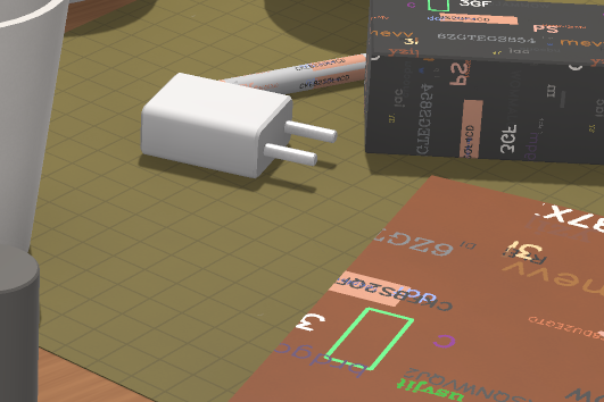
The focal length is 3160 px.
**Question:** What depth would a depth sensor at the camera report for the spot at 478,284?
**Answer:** ~961 mm.

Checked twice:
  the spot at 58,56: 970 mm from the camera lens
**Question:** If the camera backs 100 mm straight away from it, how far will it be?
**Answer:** 1070 mm.

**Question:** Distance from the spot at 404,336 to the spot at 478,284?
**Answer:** ~41 mm.

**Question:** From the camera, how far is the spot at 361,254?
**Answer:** ~978 mm.

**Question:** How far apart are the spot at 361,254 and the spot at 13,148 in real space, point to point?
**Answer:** ~112 mm.

